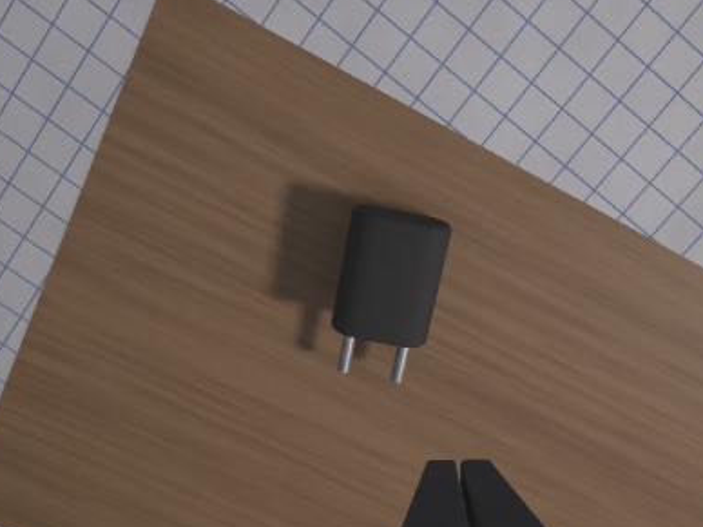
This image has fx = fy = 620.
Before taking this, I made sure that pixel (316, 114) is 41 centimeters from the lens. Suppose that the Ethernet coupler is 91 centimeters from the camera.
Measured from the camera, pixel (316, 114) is 41 centimeters away.
